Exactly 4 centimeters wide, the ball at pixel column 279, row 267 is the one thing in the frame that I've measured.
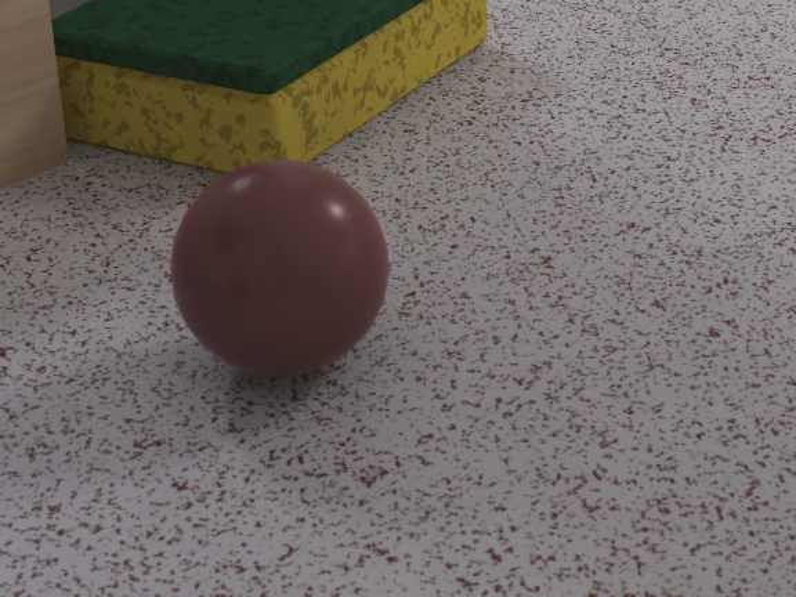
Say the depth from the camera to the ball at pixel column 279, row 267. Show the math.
True size = 4.0 cm (given)
Edge pixels: (202, 344), (355, 191)
Size in pixels = sqrt((355 - 202)^2 + (344 - 191)^2) = 216 px
Focal length: about 1990 px
Depth = focal length * true size / size in pixels = 1990 * 4.0 / 216 = 36.9 cm
